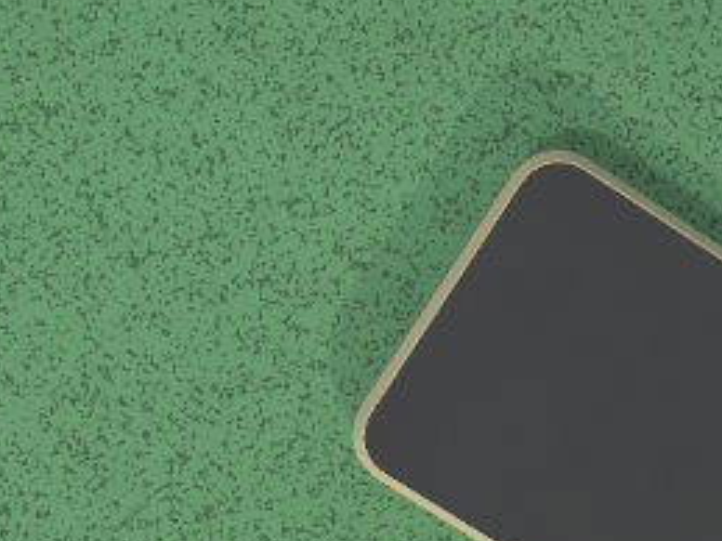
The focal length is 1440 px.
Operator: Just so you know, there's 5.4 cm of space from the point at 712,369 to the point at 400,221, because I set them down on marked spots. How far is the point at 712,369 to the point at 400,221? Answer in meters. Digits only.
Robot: 0.054
